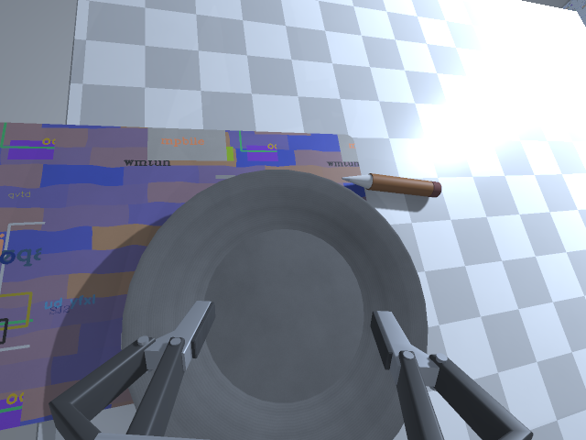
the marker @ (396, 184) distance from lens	0.3 metres.
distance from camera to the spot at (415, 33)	0.41 metres.
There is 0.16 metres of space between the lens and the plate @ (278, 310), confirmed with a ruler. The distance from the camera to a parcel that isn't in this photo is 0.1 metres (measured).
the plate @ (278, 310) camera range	0.16 metres.
